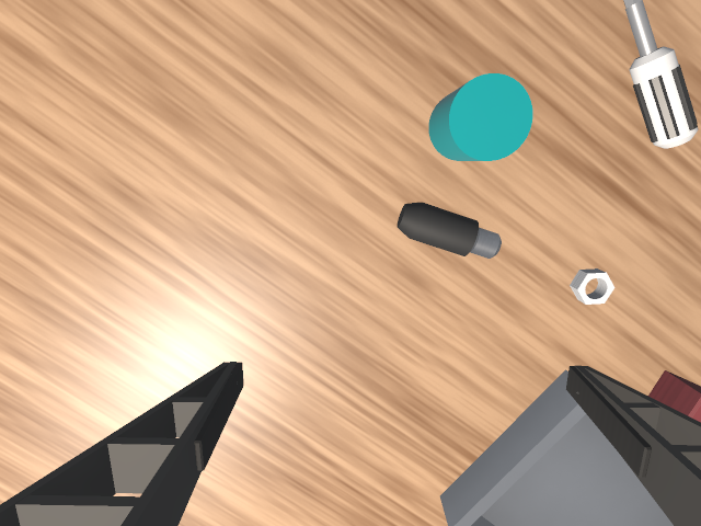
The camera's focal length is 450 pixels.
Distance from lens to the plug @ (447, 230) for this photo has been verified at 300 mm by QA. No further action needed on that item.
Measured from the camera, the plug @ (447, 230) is 300 mm away.
